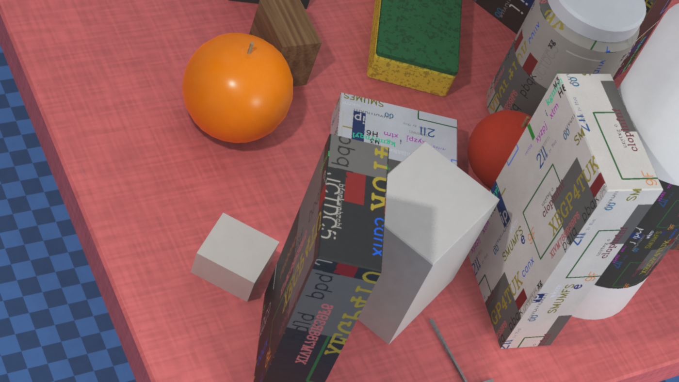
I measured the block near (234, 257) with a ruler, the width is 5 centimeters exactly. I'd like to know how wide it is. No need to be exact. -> 5 centimeters
